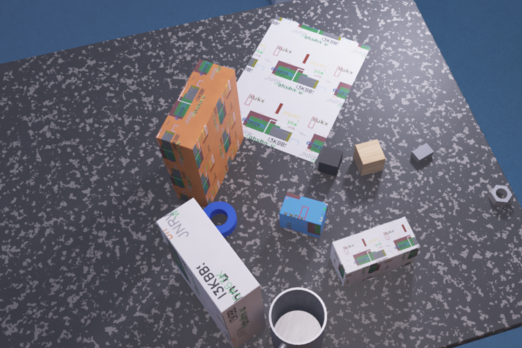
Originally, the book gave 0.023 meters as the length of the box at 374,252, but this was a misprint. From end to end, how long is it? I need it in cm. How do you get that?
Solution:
Distance from the camera ≈ 101.1 cm
Opposite edges: (333, 266), (415, 236)
Size in the image = √((415 - 333)² + (266 - 236)²) = 87 px
Focal length ≈ 630 px
Actual size = distance from the camera · size in the image / focal length = 101.1 · 87 / 630 = 14.0 cm
